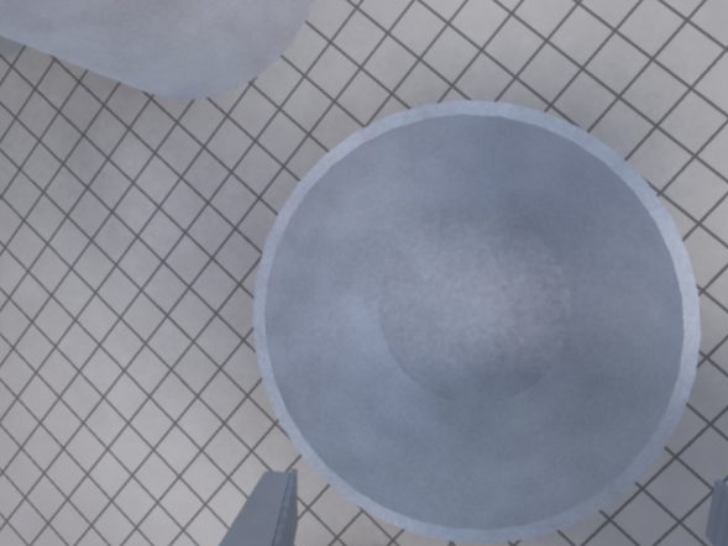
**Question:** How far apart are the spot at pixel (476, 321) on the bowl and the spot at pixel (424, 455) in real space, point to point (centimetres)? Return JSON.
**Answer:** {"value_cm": 3.7}

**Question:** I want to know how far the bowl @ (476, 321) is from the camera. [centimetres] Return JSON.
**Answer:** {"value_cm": 16.4}

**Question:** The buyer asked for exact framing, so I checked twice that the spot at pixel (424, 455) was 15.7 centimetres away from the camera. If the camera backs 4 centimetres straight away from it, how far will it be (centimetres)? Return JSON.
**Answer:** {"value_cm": 19.7}

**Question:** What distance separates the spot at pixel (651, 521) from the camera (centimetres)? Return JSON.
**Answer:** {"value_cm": 15.8}

